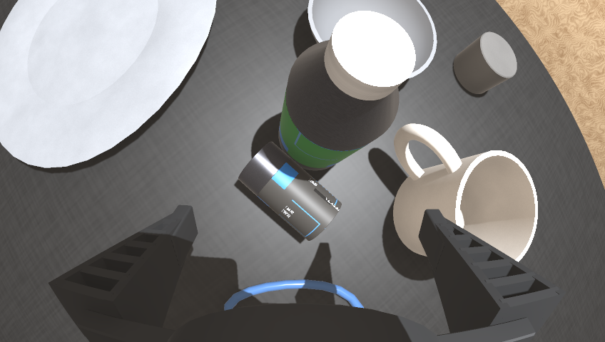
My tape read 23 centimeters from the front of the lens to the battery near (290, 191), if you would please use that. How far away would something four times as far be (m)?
0.92 m
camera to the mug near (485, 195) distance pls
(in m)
roughly 0.254 m
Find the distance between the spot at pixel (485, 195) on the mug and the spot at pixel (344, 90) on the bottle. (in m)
roughly 0.21 m
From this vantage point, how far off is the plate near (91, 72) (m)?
roughly 0.256 m
